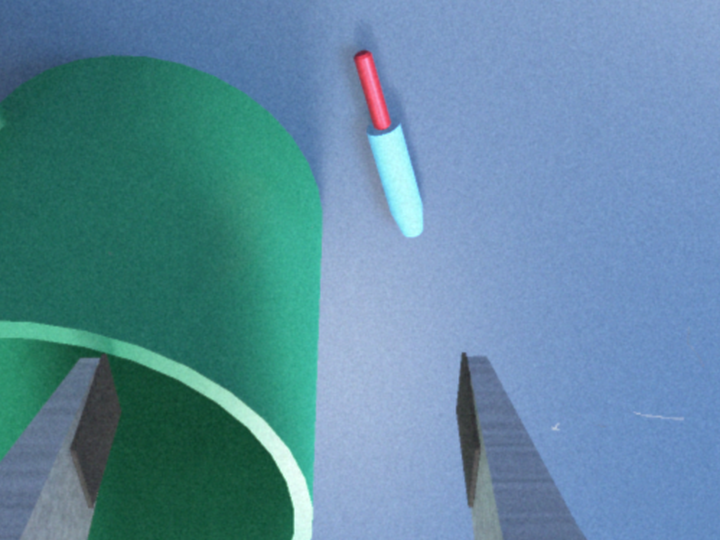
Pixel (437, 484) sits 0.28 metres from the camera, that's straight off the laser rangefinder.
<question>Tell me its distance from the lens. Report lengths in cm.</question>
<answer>That's given as 28 centimeters.</answer>
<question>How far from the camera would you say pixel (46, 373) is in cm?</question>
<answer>21.5 centimeters.</answer>
